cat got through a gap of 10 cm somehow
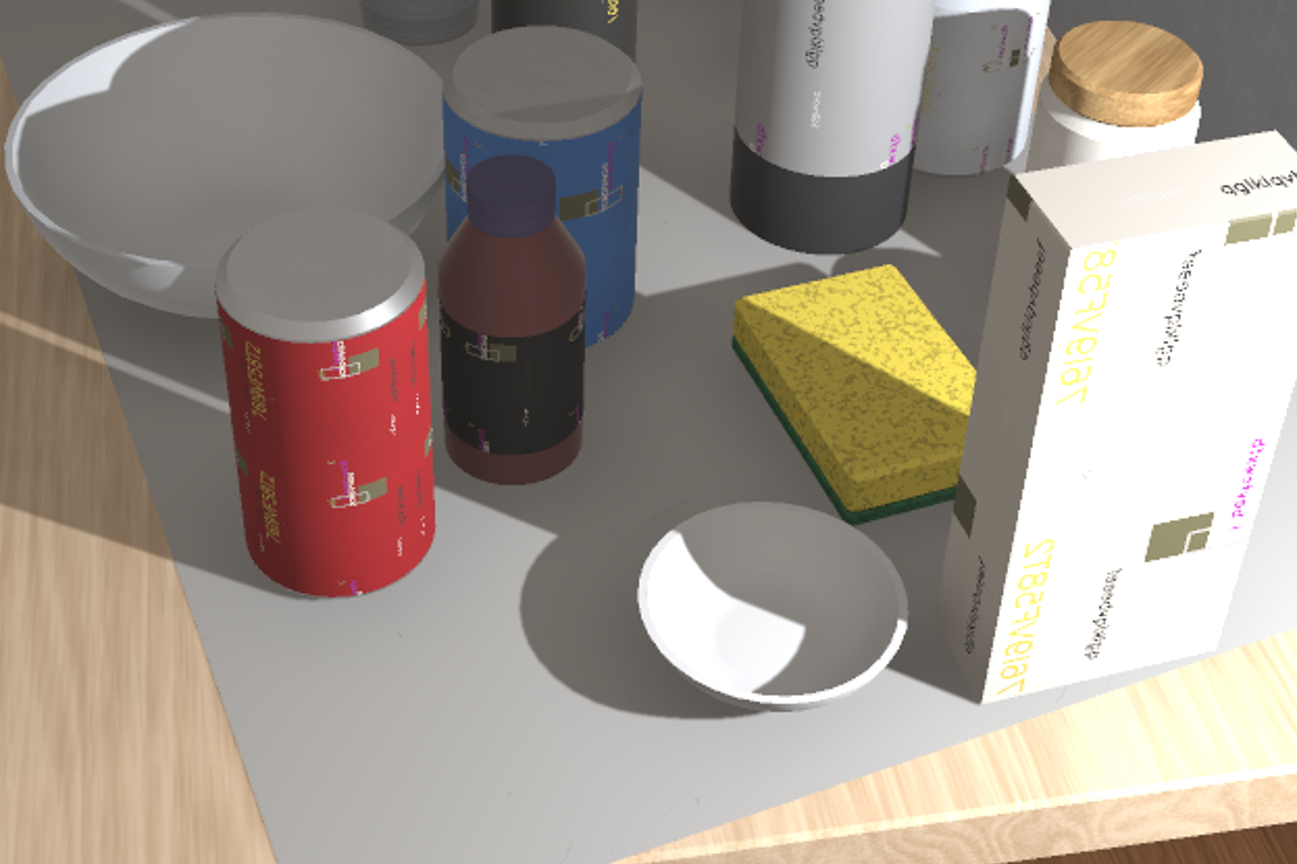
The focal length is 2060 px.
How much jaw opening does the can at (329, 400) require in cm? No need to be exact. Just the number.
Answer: 6
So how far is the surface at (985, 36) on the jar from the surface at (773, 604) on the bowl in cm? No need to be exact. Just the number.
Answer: 28
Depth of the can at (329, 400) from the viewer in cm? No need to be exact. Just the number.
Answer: 64
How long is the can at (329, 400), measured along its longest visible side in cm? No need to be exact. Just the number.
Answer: 13
